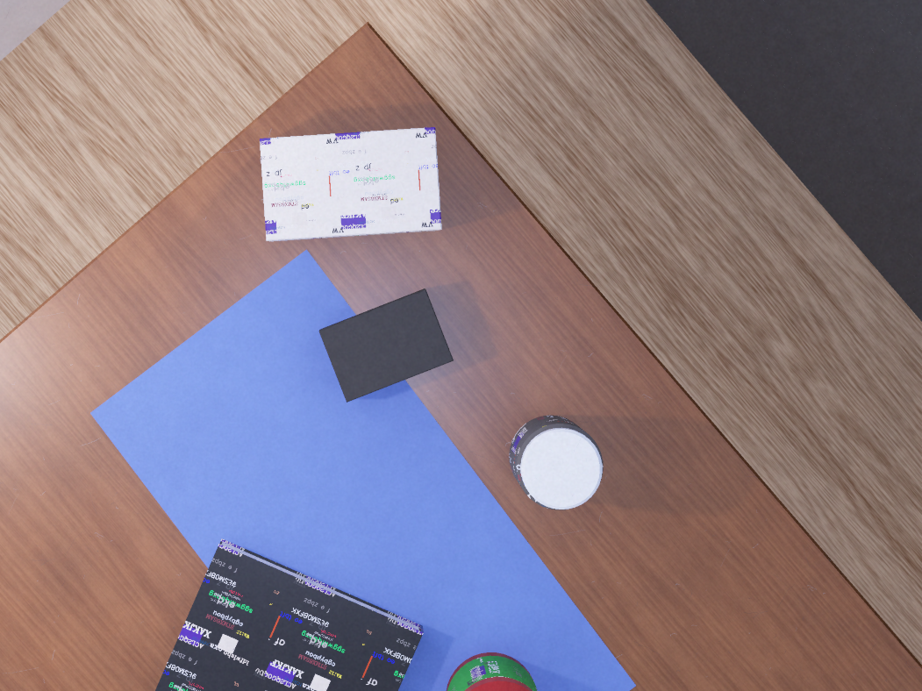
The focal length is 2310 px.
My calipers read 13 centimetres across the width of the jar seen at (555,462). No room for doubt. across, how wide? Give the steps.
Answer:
Real size ≈ 13.0 cm (from the question)
Answer: 13.0 cm
